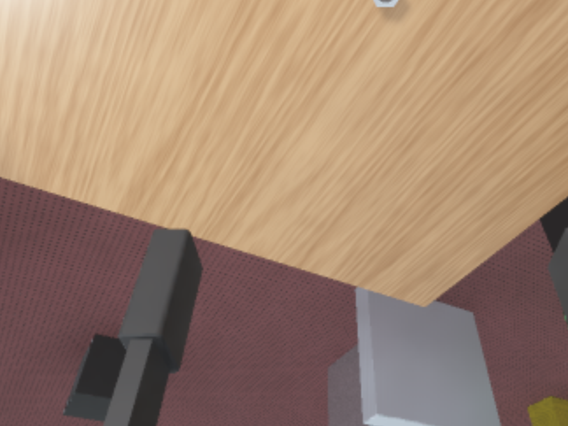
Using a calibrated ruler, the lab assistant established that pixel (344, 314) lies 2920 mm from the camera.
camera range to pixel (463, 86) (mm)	388
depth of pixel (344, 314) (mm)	2920
